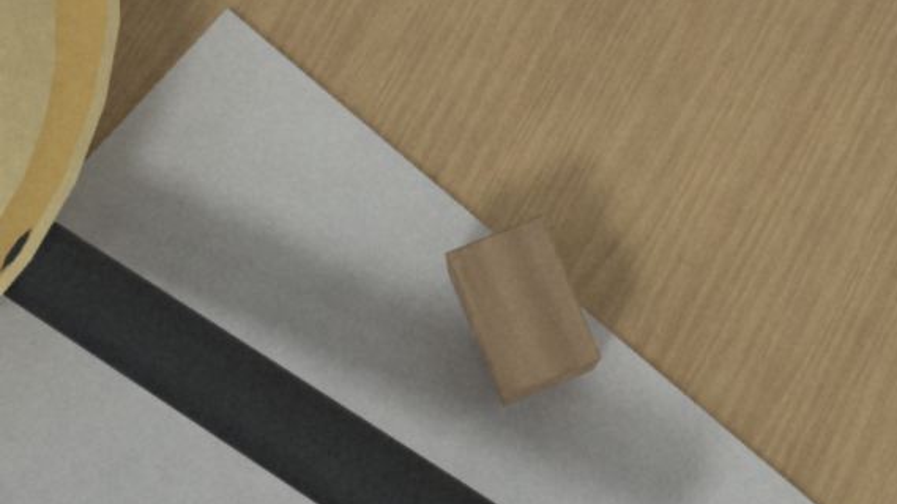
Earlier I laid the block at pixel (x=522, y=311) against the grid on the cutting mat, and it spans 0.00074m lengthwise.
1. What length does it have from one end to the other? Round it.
That 0.00074m doesn't fit this picture. I'd estimate 0.04m.
